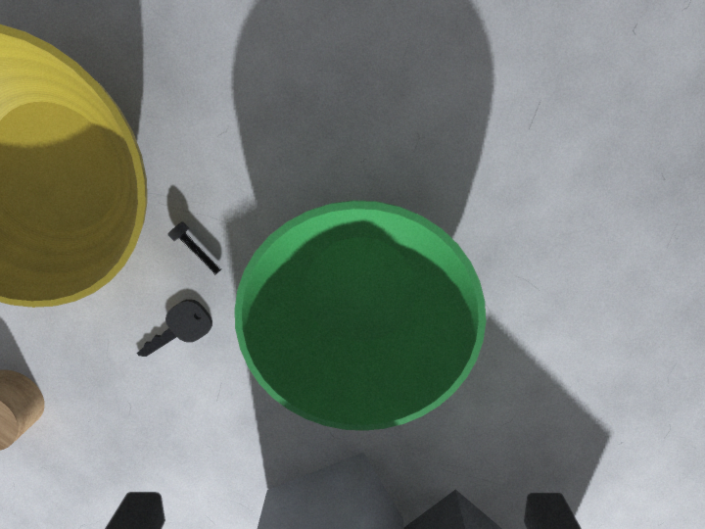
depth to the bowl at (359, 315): 22.9cm
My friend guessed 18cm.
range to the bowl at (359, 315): 22.9cm
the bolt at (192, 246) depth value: 21.8cm
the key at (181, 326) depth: 23.5cm
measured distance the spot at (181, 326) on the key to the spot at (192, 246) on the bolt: 4.6cm
